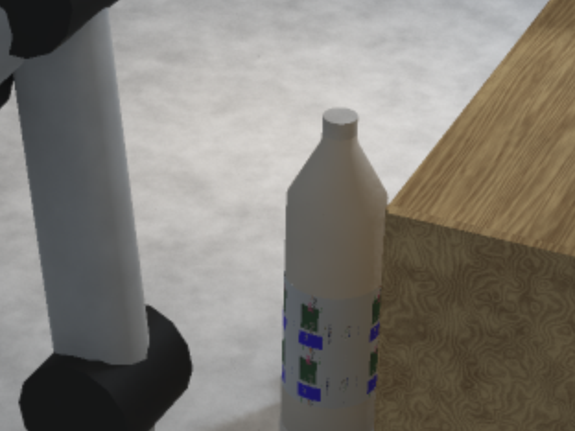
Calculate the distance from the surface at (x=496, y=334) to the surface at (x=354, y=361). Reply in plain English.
roughly 0.41 m

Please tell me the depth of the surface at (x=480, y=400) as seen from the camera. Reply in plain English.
That's 1.68 m.

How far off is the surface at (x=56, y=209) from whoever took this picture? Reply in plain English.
Approximately 1.7 m.

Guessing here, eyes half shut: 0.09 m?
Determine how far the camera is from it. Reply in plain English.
Looks like 1.7 m.

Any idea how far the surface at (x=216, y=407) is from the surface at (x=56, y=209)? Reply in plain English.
They're about 0.47 m apart.

